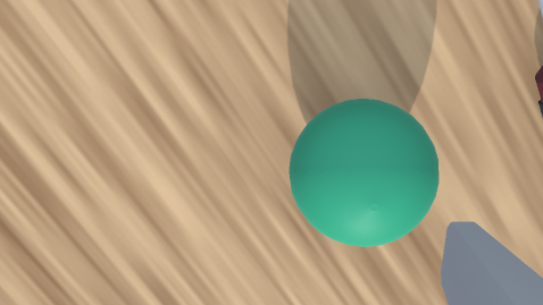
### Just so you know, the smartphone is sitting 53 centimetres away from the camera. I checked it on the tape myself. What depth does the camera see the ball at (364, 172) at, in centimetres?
approx. 15.8 centimetres

